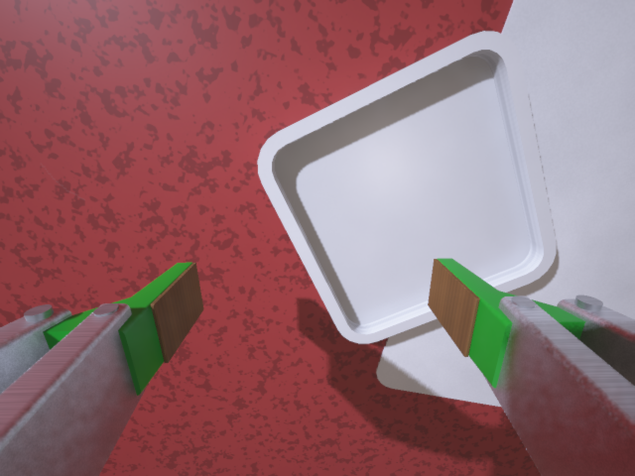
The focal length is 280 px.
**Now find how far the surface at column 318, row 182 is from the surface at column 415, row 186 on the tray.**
approximately 41 mm

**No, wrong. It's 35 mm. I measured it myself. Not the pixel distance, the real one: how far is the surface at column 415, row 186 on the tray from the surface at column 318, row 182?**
35 mm

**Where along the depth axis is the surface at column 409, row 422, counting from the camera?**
approximately 143 mm

